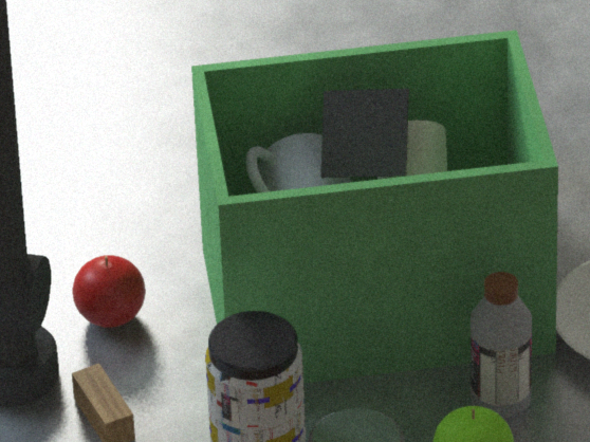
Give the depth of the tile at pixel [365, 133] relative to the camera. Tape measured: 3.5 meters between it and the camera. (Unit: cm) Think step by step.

Depth = 350.0 cm (from the question)
No estimate is needed, so the answer is 350.0 cm.
